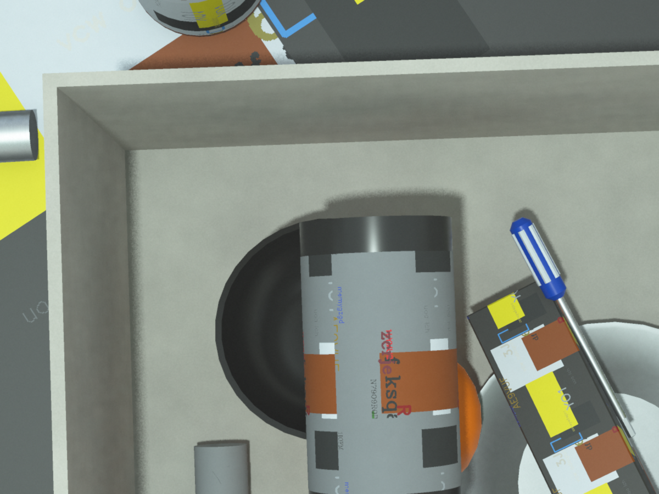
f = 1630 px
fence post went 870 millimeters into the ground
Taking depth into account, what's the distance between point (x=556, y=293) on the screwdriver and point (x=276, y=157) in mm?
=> approximately 172 millimeters
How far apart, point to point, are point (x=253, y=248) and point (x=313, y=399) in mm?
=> approximately 106 millimeters
